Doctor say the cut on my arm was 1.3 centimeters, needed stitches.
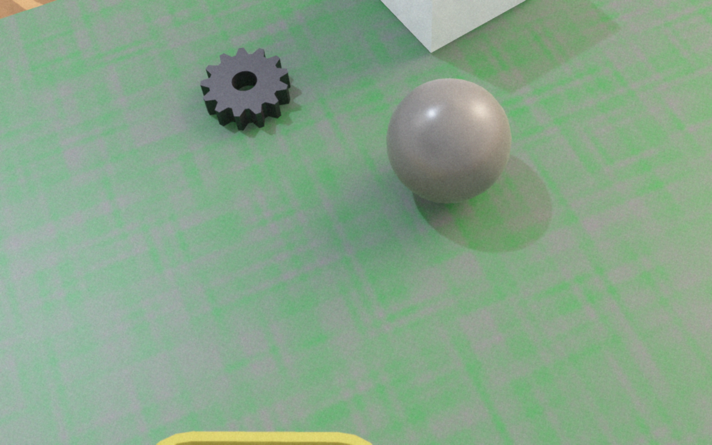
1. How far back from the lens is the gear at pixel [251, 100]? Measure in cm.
33.2 centimeters.
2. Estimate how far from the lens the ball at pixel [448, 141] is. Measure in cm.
28.1 centimeters.
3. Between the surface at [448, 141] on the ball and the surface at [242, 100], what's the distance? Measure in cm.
9.1 centimeters.
